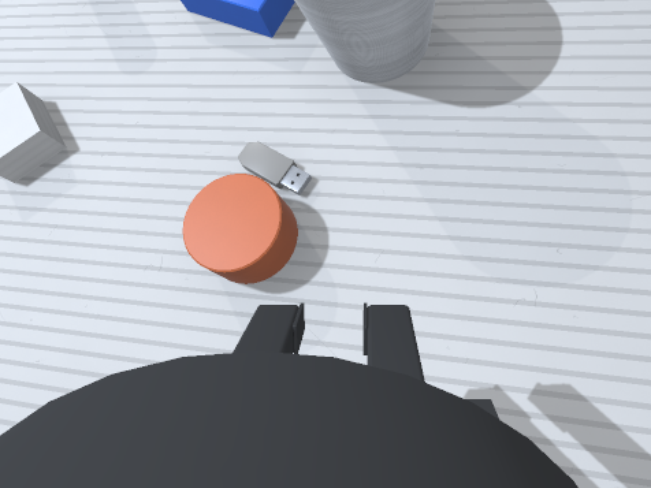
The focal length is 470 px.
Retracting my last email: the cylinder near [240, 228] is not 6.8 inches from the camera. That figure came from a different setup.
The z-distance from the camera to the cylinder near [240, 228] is 9 inches.
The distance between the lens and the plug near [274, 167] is 10.1 inches.
